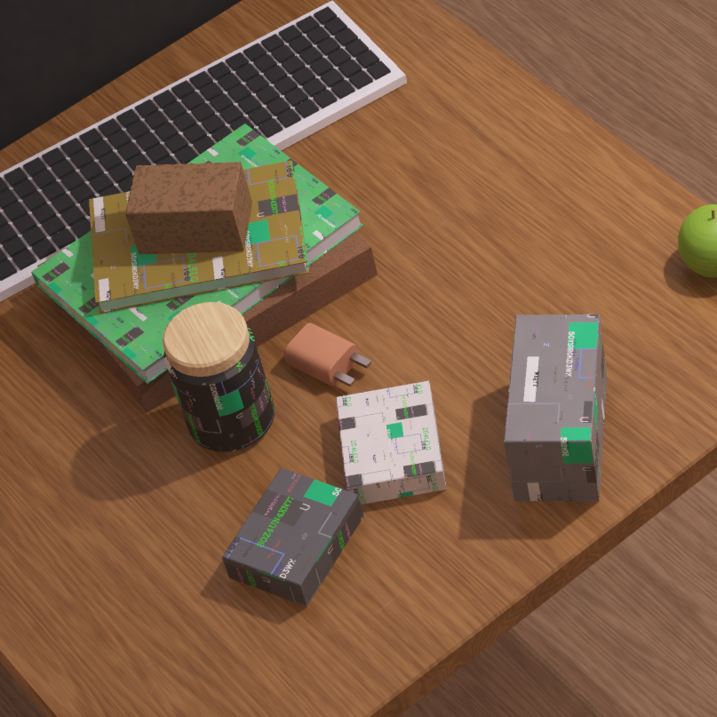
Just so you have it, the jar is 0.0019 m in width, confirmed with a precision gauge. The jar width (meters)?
Roughly 0.07 m. The 0.0019 m figure must have the wrong number or unit.

